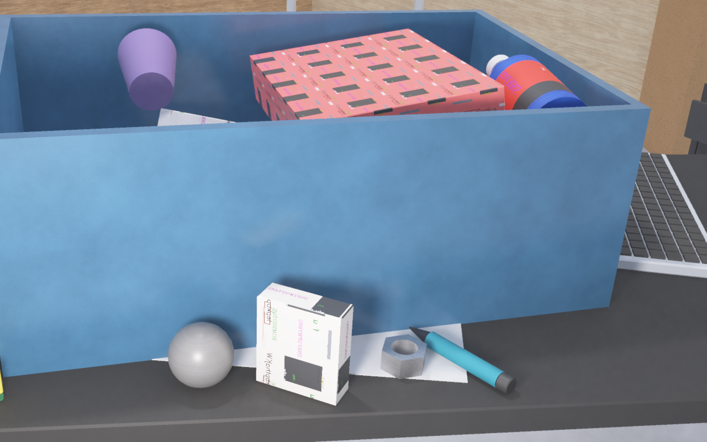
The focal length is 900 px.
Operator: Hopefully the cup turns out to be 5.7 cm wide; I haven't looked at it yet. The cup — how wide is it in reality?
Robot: 6.3 cm
